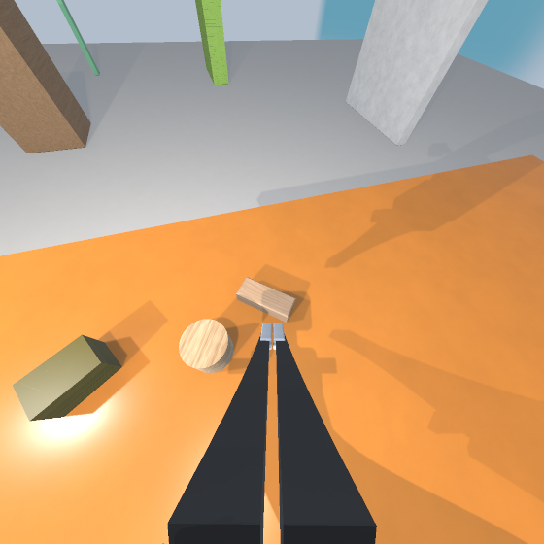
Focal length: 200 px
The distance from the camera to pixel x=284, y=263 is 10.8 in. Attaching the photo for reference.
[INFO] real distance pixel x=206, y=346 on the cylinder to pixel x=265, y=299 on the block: 3.1 in
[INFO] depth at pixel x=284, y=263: 10.8 in
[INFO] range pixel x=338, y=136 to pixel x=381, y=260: 78.3 in
